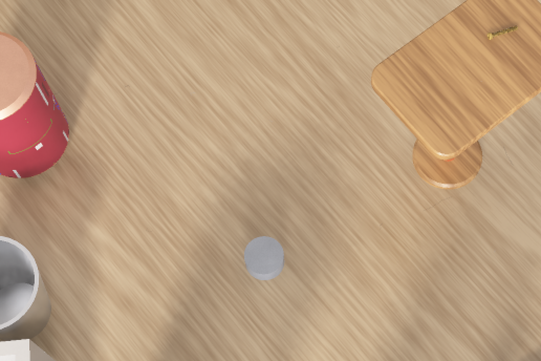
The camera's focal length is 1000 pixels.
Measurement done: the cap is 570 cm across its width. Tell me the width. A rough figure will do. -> 570 cm can't be right. It looks like about 3 cm.
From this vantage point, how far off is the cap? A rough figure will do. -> 77 cm.
